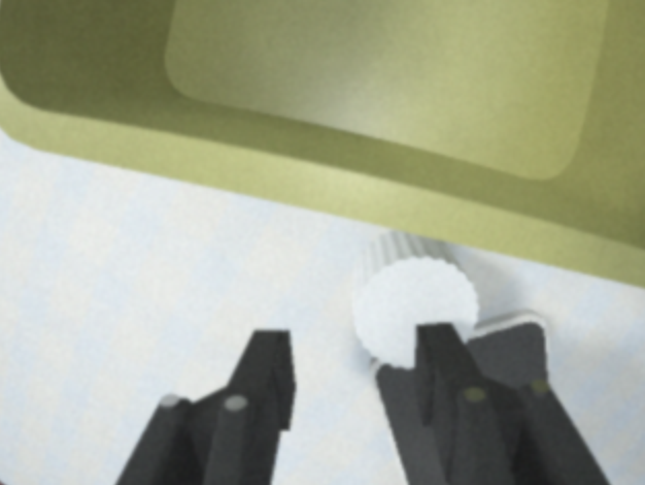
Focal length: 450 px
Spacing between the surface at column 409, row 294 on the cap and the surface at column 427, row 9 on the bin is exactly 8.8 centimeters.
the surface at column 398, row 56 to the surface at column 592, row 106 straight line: 6.8 centimeters
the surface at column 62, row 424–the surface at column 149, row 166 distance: 20.1 centimeters
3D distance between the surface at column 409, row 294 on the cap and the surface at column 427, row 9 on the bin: 8.8 centimeters
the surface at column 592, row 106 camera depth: 12.5 centimeters
